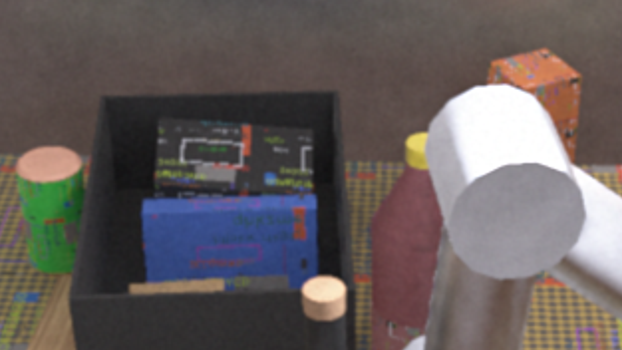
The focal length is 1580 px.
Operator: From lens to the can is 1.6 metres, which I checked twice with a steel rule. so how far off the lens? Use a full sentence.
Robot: The range from the camera to the can is 1.6 metres.
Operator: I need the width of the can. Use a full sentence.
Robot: Width-wise, the can comes in at 0.06 metres.
